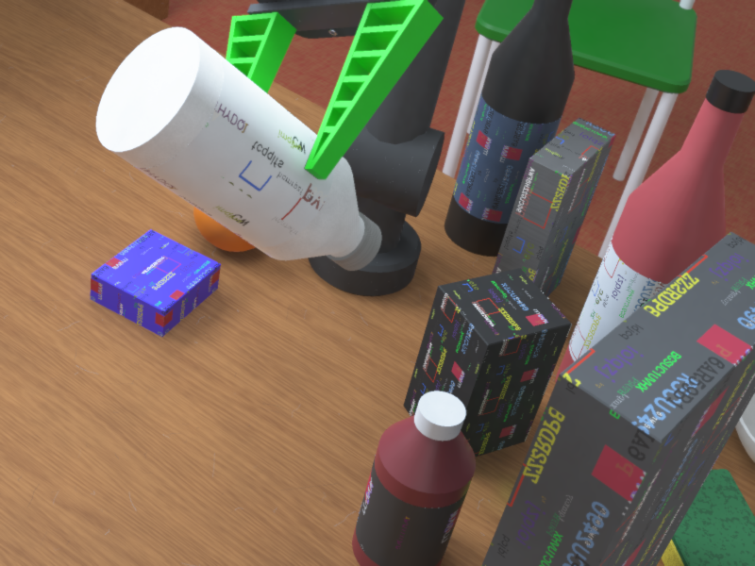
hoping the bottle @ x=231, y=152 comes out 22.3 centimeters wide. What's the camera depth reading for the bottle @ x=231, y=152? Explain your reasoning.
Real span ≈ 6.2 cm
Endpoints: (210, 216), (282, 107)
Span in pixels = sqrt((282 - 210)^2 + (216 - 107)^2) = 131 px
Focal length ≈ 1100 px
Depth = focal length * real span / span in pixels = 1100 * 6.2 / 131 = 52.1 cm
